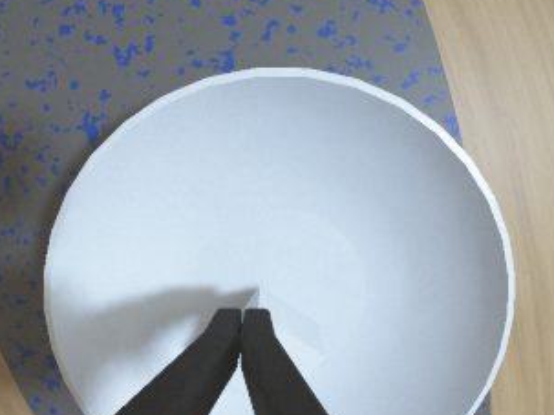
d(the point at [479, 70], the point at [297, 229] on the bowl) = 4.5 in
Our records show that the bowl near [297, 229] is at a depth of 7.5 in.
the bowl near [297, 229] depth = 7.5 in
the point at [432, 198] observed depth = 6.5 in
